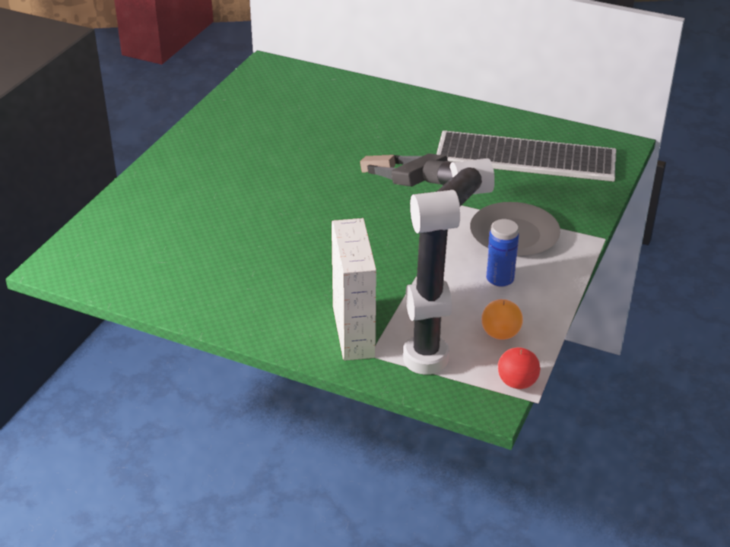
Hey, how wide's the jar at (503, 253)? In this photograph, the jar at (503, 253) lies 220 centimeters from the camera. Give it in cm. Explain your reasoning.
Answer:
Depth = 220.0 cm (your figure)
Edges: (488, 251), (516, 254)
Size in the image = √((516 − 488)² + (254 − 251)²) = 28 px
Focal length ≈ 1180 px
Real size = depth × size in the image ÷ focal length = 220.0 × 28 ÷ 1180 = 5.2 cm
